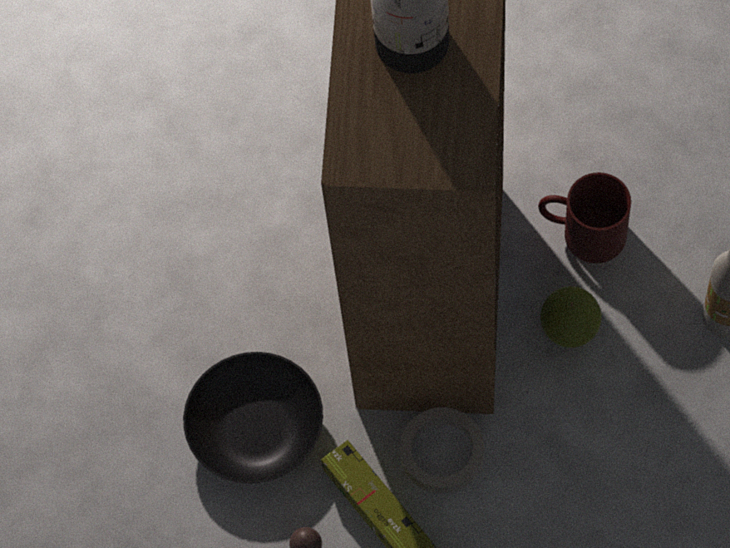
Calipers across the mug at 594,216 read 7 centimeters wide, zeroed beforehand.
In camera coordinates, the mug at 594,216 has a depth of 210 centimeters.
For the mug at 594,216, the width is 7 centimeters.
